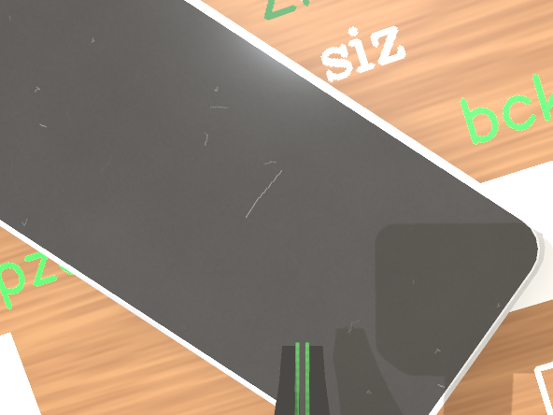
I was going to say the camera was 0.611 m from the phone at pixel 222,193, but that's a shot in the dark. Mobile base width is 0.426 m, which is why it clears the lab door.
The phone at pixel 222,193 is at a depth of 0.177 m.
